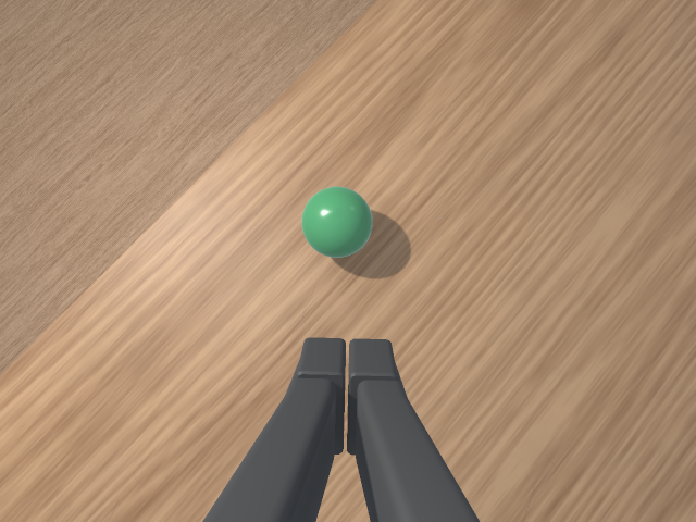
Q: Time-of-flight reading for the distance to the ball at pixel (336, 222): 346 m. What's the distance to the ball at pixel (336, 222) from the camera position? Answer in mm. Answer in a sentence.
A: Roughly 346 mm. The 346 m figure must have the wrong number or unit.
